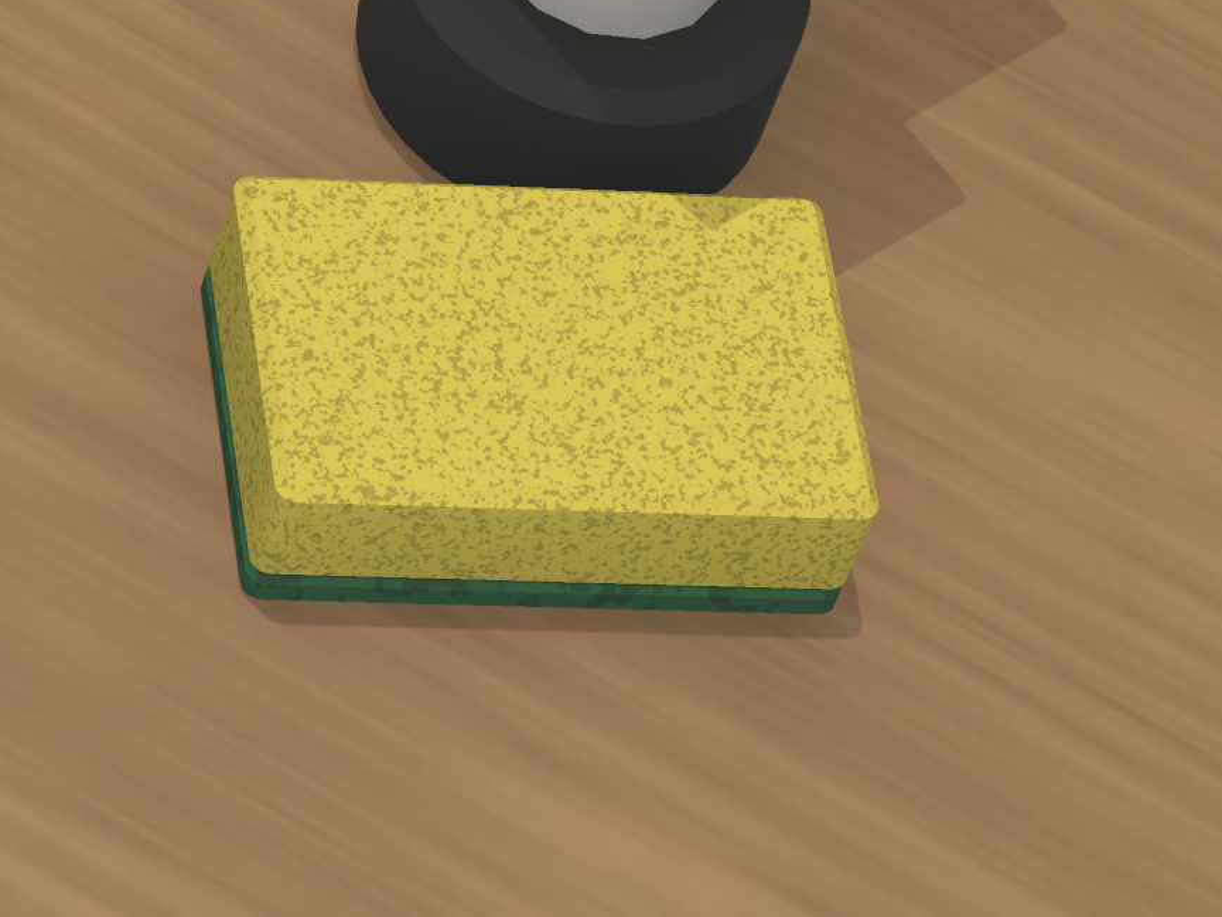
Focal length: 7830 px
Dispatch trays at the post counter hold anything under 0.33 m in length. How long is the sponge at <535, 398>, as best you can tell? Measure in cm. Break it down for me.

Distance from the camera ≈ 122.9 cm
Opposite edges: (214, 387), (859, 404)
Span in the image = √((859 - 214)² + (404 - 387)²) = 645 px
True span = distance from the camera · span in the image / focal length = 122.9 · 645 / 7830 = 10.1 cm
